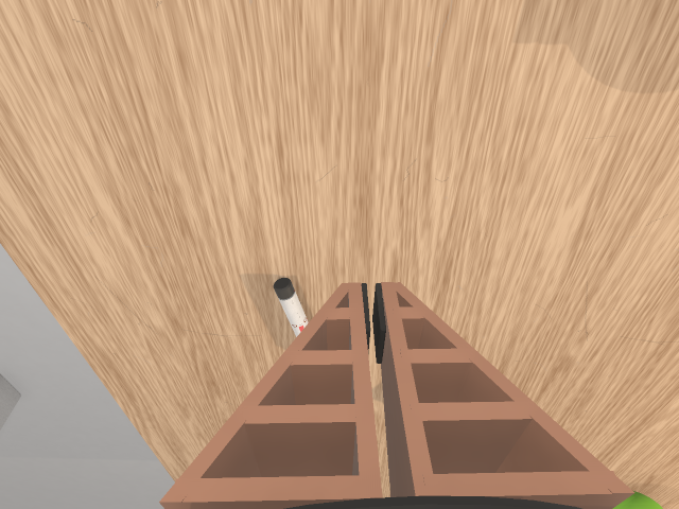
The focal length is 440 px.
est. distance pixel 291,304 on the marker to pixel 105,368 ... 192 mm
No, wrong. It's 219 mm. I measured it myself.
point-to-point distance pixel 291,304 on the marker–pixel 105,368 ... 219 mm
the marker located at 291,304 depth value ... 324 mm
